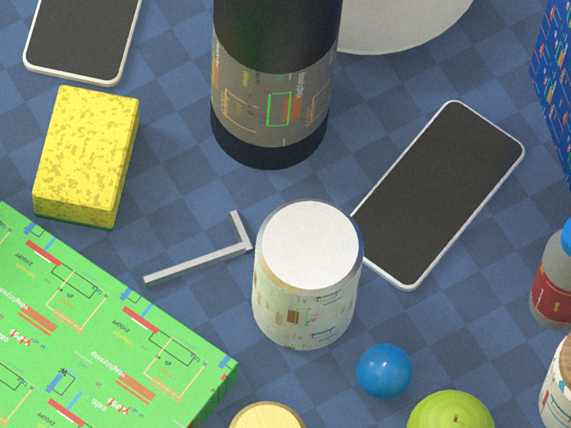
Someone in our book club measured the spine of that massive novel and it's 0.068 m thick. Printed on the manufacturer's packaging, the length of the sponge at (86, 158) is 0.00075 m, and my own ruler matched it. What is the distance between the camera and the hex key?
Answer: 1.84 m or so.
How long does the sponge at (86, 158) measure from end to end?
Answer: It looks closer to 0.1 m, so I'd double-check that 0.00075 m.
